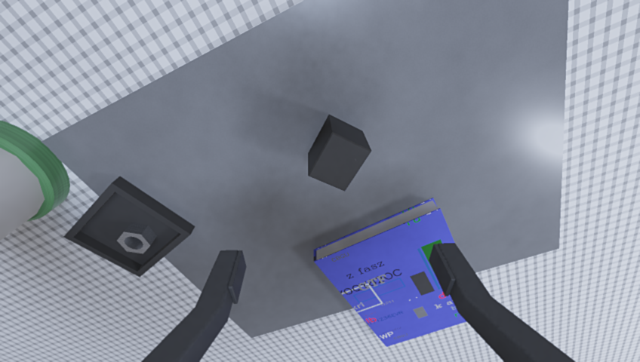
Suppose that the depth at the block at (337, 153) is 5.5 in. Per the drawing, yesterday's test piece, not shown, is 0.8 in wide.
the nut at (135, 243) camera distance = 7.8 in
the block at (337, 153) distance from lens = 5.5 in
